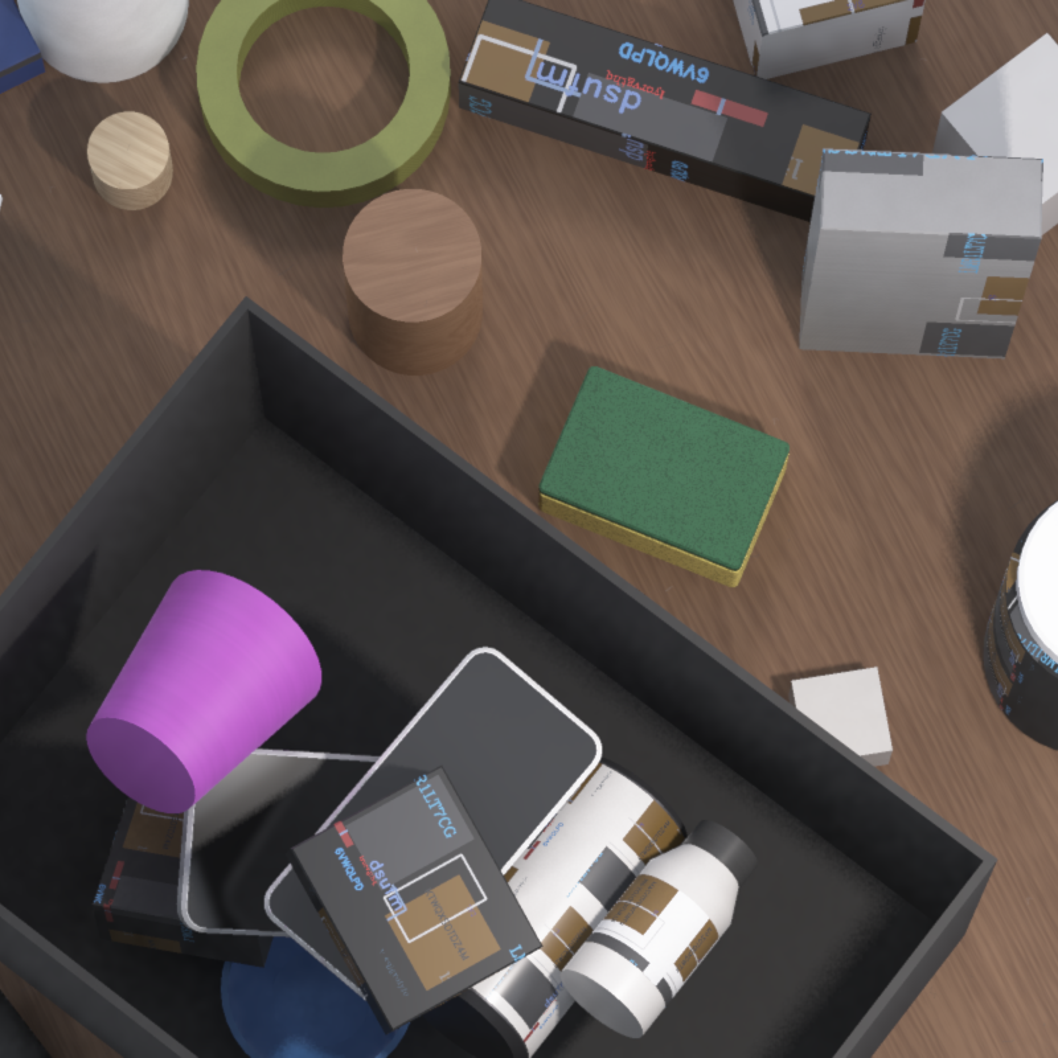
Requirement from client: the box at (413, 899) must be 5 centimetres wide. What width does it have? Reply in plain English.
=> 7 centimetres or so.
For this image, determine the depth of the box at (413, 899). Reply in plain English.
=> It's roughly 228 centimetres from the lens.
